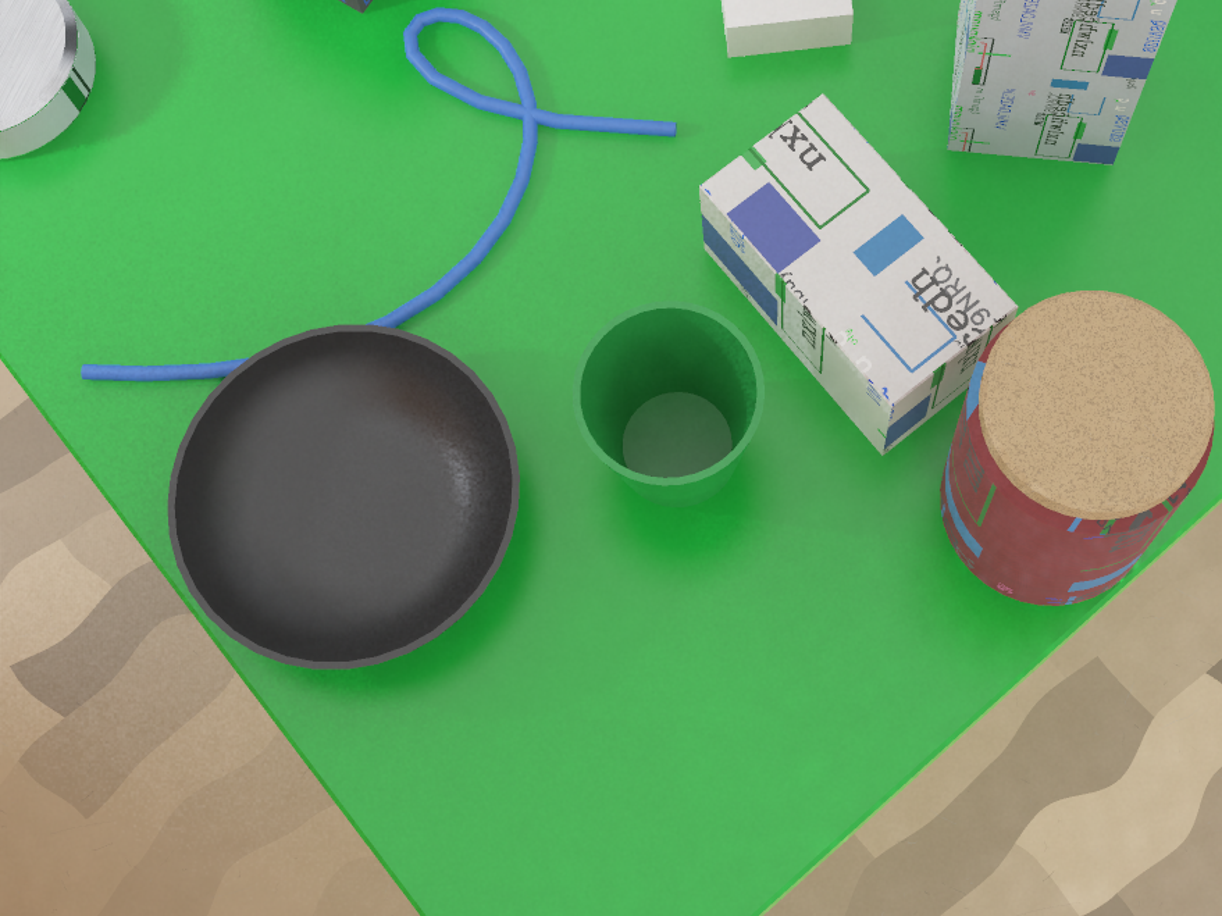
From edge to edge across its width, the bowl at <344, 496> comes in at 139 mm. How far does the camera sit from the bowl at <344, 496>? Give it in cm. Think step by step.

True size ≈ 13.9 cm (given)
Endpoints: (219, 385), (467, 608)
Apparent size = √((467 - 219)² + (608 - 385)²) = 334 px
Focal length ≈ 2050 px
Distance = focal length × true size / apparent size = 2050 × 13.9 / 334 = 85.3 cm
